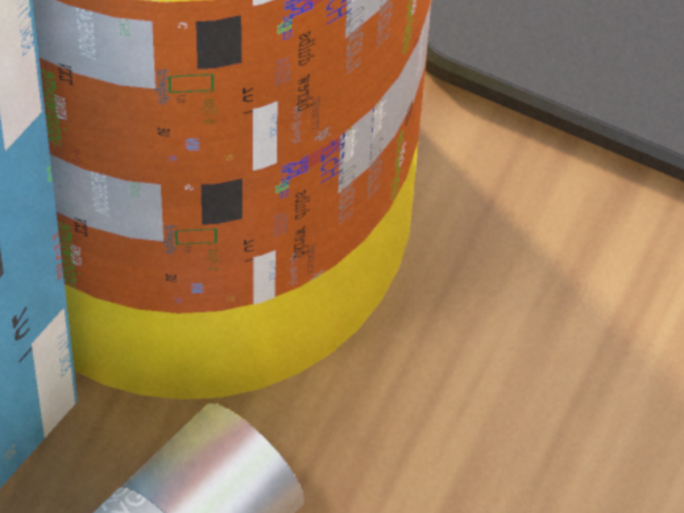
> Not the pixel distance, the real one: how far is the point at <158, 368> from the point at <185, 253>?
It comes to 5.2 centimeters.
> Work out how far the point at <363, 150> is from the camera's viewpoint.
Close to 63.1 centimeters.
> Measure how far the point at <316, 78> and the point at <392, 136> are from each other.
I get 5.1 centimeters.
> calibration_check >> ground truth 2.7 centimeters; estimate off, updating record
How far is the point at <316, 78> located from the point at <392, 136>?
2.7 centimeters
